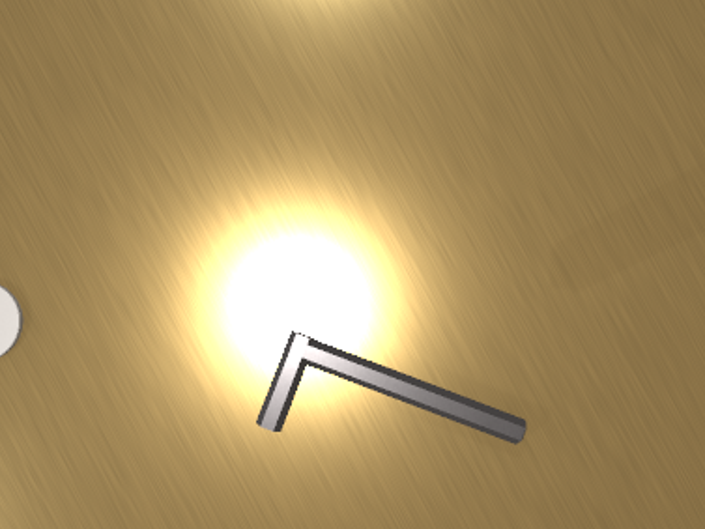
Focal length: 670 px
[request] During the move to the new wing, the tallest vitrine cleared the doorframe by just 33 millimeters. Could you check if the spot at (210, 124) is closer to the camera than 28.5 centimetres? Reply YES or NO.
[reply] YES
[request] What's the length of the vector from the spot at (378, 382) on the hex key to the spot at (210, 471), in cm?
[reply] 5.4
